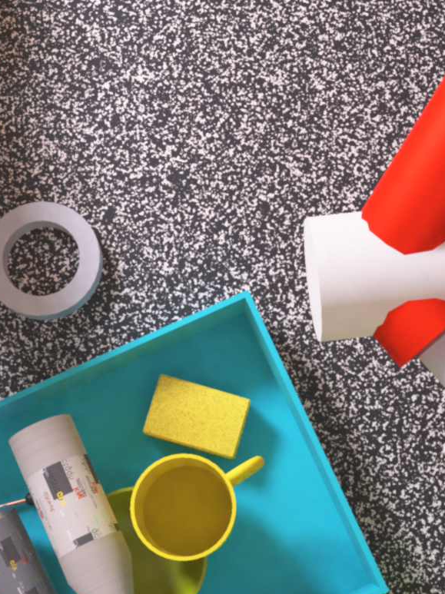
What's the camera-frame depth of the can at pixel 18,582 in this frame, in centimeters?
The depth is 96.4 cm.
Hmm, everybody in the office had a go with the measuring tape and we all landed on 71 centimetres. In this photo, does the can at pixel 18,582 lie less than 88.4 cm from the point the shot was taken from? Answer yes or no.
yes
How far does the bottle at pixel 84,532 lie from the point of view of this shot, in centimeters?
Depth: 68.7 cm.
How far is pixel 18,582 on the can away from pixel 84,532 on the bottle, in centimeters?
I get 6.4 cm.
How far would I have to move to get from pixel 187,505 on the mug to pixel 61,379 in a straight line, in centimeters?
It comes to 12 cm.
